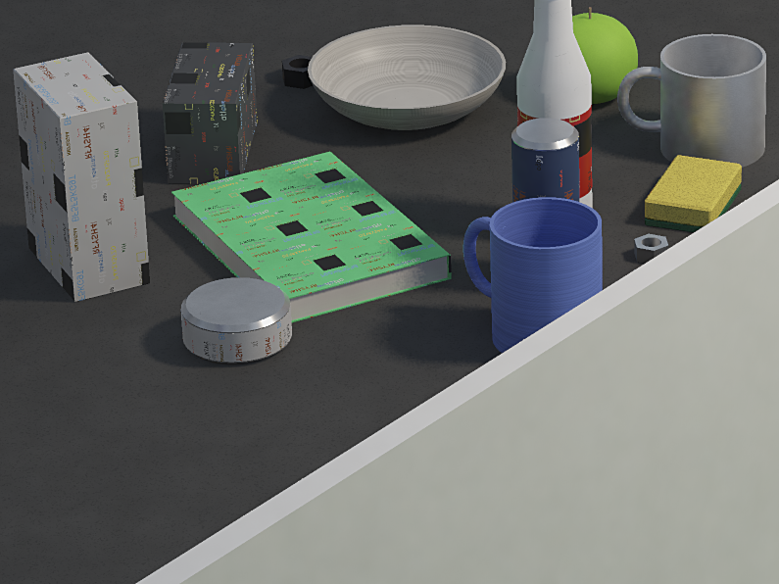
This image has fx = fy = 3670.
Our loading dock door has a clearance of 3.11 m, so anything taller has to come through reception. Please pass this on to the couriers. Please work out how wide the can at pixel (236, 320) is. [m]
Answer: 0.08
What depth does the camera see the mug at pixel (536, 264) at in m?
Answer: 2.78
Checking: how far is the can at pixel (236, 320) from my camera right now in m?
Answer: 2.82
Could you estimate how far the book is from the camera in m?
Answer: 2.97
